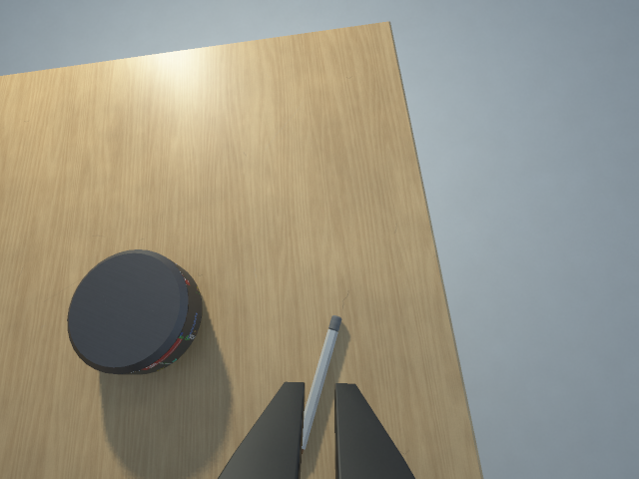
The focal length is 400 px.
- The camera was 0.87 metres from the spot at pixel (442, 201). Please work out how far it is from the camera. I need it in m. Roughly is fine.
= 0.87
